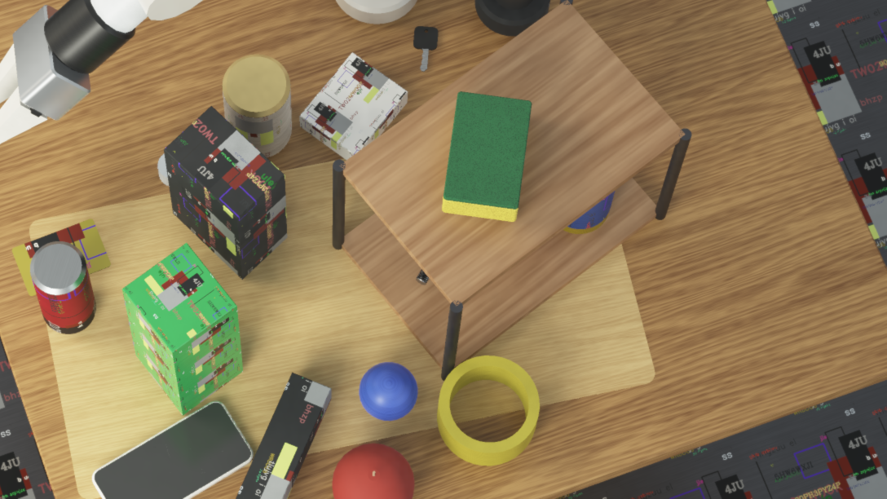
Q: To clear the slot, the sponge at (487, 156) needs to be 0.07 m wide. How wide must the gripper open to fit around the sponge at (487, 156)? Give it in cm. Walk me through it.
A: Distance: about 267.5 cm
Edges: (449, 151), (523, 161)
Apparent size = sqrt((523 - 449)^2 + (161 - 151)^2) = 75 px
Focal length: about 2950 px
True size = distance * apparent size / focal length = 267.5 * 75 / 2950 = 6.8 cm
